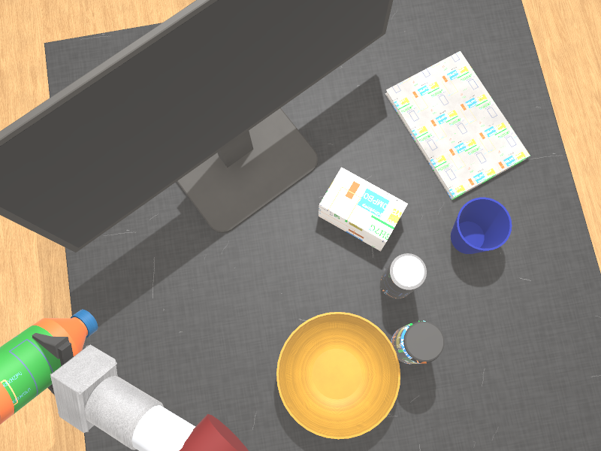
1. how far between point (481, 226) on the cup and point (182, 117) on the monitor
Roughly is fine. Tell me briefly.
~54 centimetres
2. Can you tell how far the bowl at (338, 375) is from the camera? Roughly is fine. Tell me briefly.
Somewhere near 101 centimetres.
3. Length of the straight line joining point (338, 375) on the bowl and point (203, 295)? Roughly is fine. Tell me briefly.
Around 25 centimetres, point to point.
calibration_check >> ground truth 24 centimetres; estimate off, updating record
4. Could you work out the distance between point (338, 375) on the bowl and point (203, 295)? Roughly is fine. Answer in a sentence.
It comes to 24 centimetres.
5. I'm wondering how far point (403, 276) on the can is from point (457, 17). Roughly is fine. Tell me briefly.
50 centimetres
